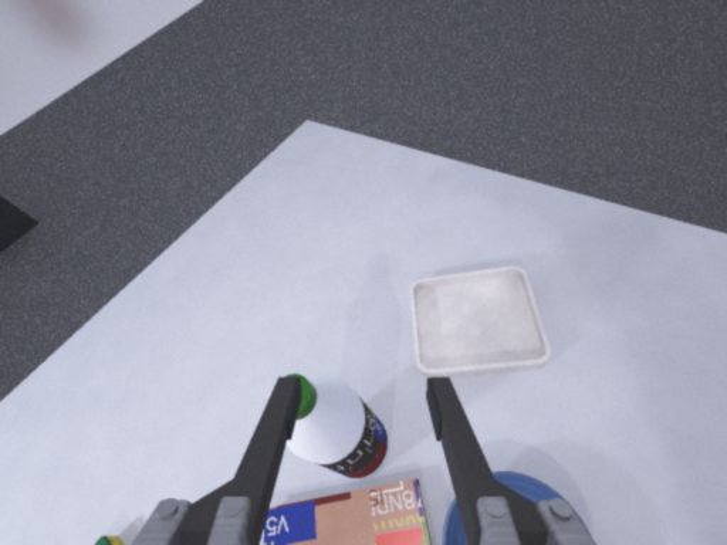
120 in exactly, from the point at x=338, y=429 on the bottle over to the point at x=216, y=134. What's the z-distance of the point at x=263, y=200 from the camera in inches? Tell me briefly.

Depth: 35.5 in.

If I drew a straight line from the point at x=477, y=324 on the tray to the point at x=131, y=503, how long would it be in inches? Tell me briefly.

23.6 in

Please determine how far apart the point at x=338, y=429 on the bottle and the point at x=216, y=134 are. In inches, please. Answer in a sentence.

That's given as 120 in.

